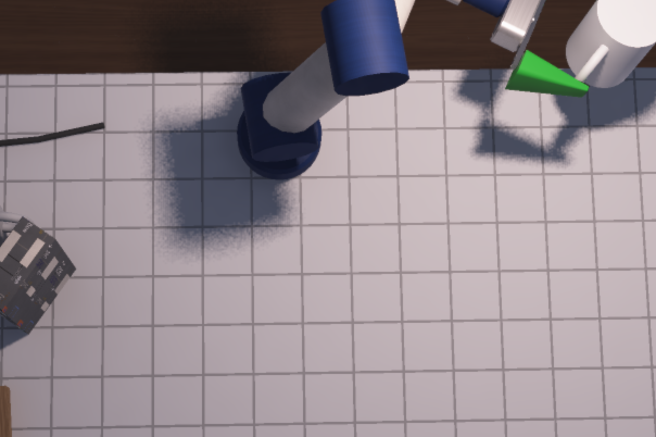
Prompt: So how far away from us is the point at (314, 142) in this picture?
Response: Depth: 1.69 metres.

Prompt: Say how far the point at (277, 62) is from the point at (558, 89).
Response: Around 0.95 metres.

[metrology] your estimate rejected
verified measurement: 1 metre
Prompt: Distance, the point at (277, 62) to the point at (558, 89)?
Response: No need to estimate: it's 1 metre.

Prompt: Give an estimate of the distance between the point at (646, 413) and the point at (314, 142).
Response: It comes to 0.48 metres.

